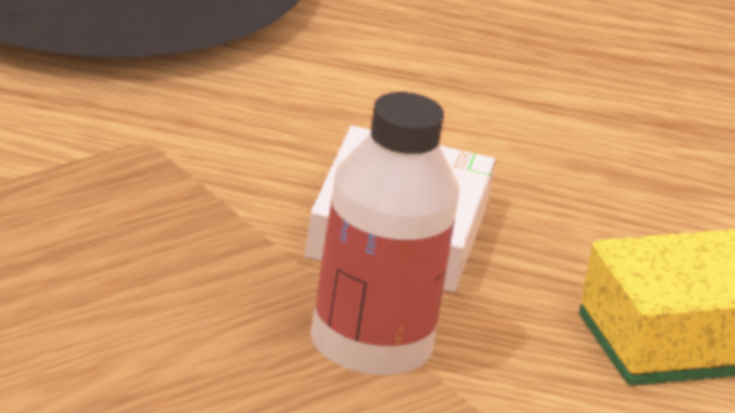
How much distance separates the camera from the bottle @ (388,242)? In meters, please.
1.38 m

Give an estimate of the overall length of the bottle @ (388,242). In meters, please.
0.12 m

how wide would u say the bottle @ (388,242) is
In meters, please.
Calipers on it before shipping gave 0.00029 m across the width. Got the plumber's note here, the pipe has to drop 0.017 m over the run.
0.00029 m can't be right. It looks like about 0.05 m.

